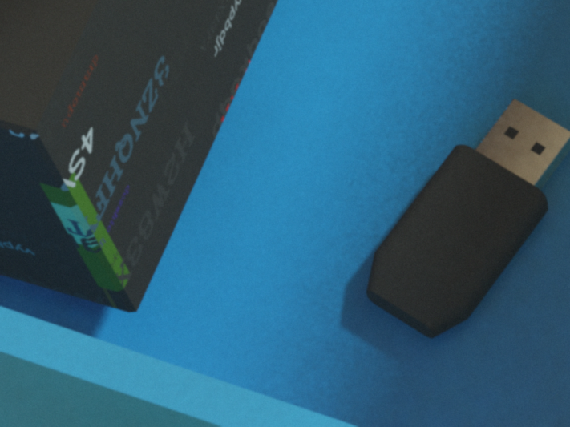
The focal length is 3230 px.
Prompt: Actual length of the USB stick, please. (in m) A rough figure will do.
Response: about 0.04 metres

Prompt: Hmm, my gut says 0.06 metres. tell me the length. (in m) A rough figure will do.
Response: about 0.04 metres

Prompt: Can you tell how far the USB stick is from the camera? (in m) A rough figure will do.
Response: about 0.52 metres

